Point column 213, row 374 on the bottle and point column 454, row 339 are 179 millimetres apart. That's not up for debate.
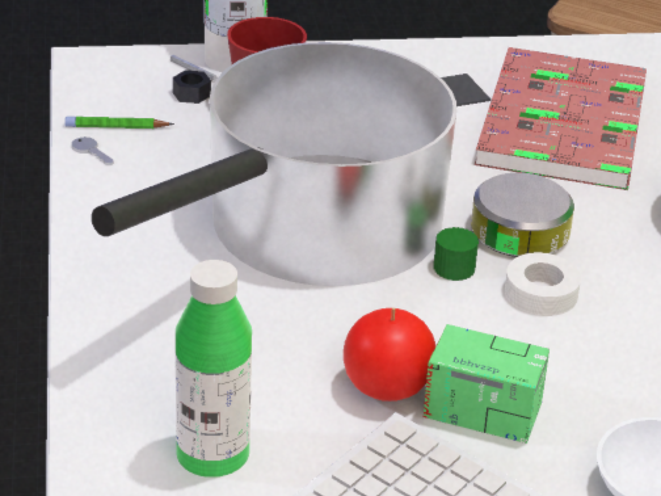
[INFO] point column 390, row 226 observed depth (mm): 1158
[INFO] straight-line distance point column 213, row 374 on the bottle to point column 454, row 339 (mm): 179
